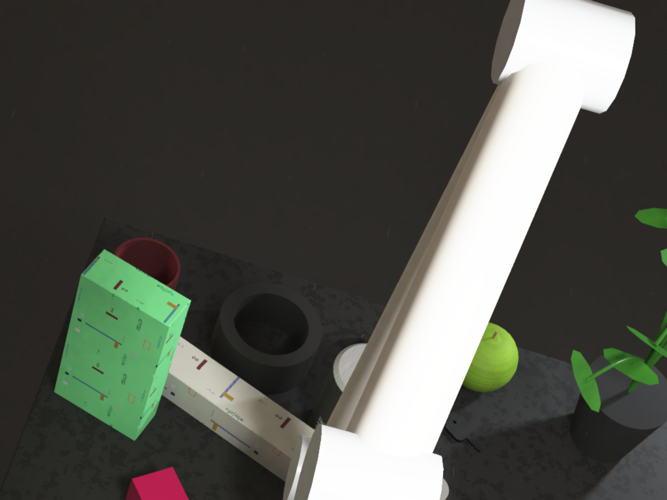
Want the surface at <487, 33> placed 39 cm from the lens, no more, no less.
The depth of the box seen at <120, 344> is 147 cm.
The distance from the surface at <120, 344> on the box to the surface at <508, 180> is 64 cm.
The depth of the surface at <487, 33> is 344 cm.
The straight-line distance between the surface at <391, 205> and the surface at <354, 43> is 43 cm.
